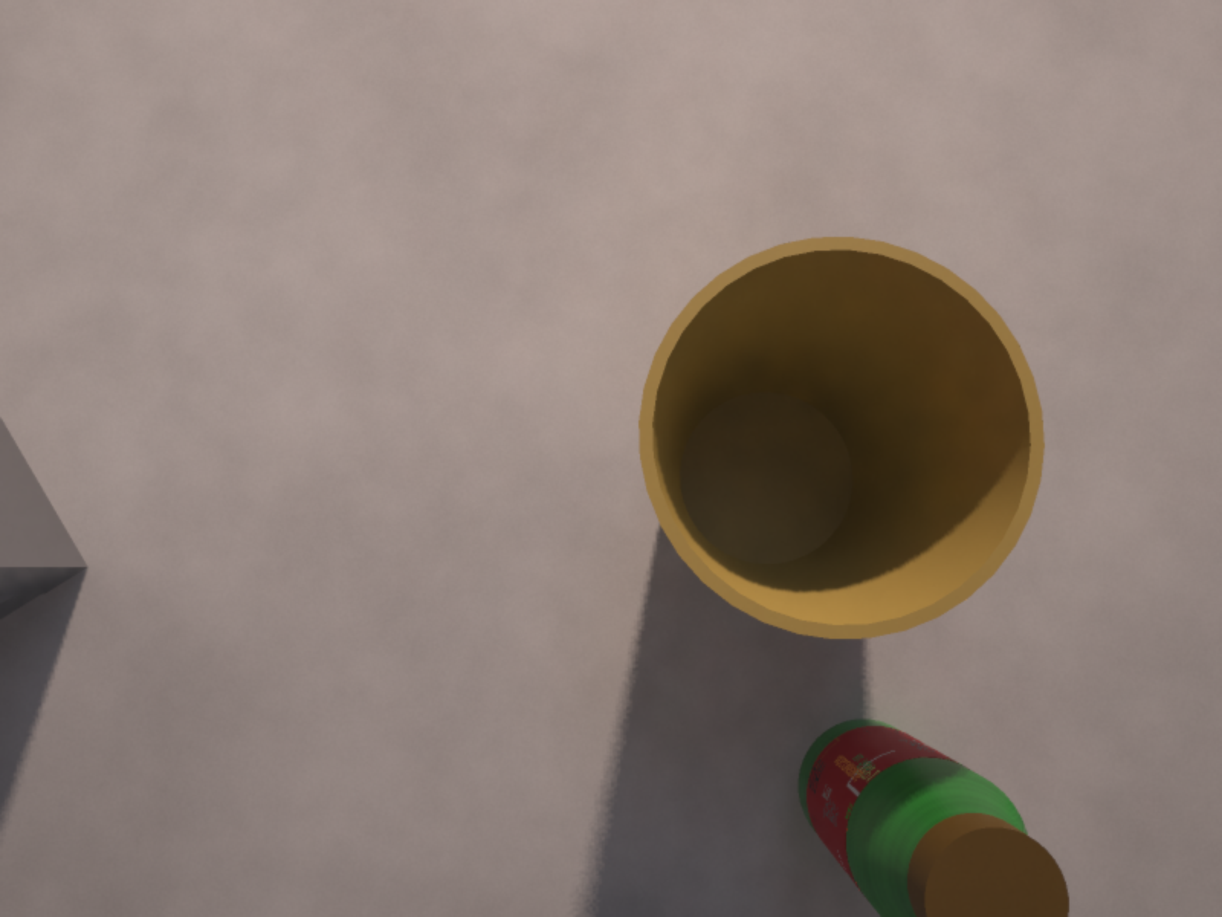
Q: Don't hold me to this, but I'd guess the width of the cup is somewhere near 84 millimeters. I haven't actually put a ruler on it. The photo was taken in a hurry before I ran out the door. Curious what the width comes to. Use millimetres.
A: roughly 88 millimeters
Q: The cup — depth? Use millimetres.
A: roughly 338 millimeters
